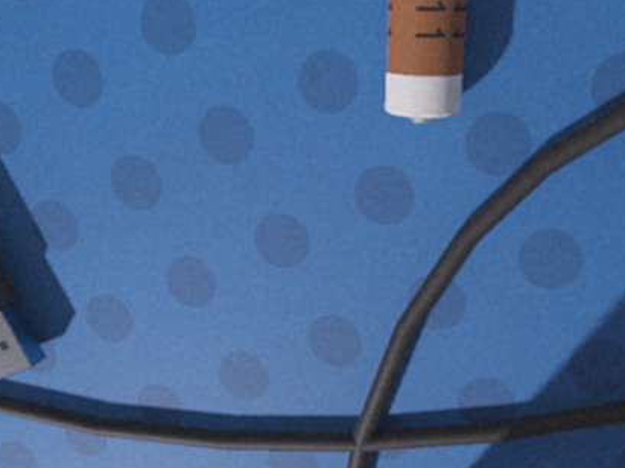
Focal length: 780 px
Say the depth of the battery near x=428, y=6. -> Looks like 4 inches.
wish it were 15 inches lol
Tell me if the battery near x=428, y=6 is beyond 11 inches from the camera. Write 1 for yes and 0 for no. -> 0
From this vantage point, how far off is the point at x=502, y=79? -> Approximately 4.4 inches.
